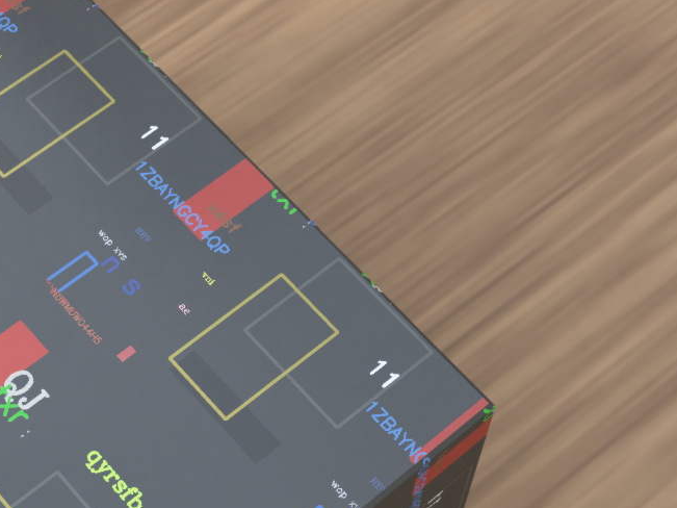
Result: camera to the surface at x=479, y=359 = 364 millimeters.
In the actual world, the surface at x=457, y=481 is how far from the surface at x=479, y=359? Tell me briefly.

I get 69 millimeters.

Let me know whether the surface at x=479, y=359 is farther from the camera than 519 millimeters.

nope

